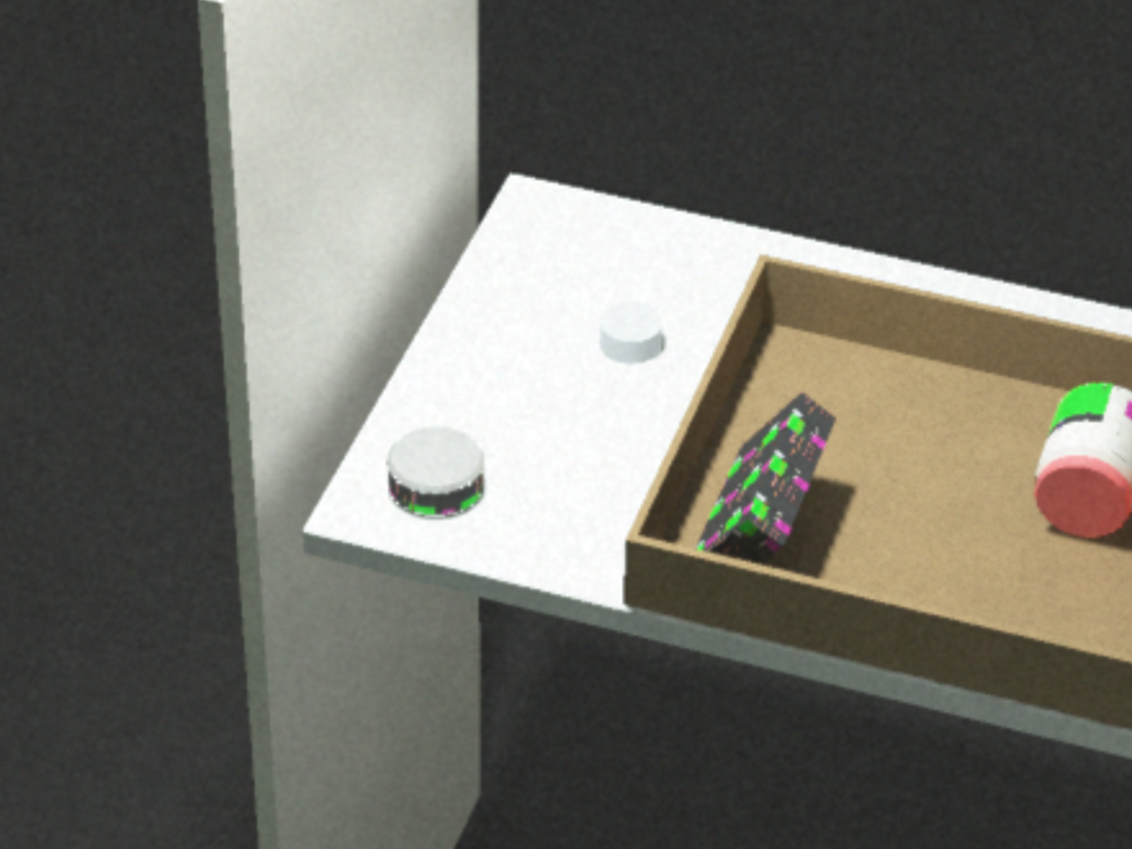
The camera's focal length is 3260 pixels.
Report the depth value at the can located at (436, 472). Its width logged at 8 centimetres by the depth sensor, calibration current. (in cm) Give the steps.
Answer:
Real size: about 8.0 cm (your figure)
Opposite edges: (387, 472), (484, 472)
Size in the image = 484 - 387 = 97 px
Distance from the camera = focal length * real size / size in the image = 3260 * 8.0 / 97 = 268.9 cm
